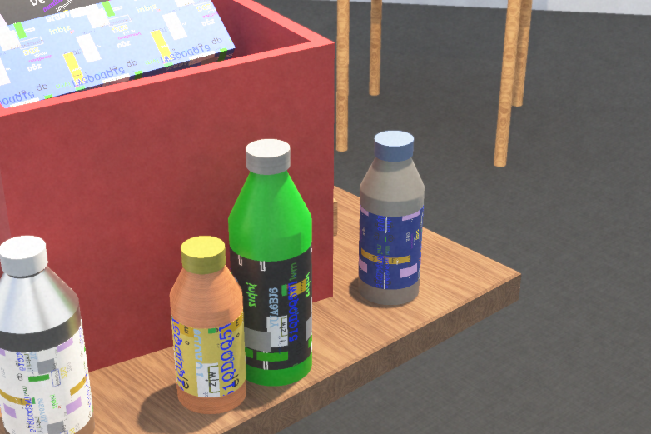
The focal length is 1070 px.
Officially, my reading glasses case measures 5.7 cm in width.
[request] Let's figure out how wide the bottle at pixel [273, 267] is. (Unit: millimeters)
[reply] 57 millimetres
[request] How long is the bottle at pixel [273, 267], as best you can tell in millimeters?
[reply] 185 millimetres
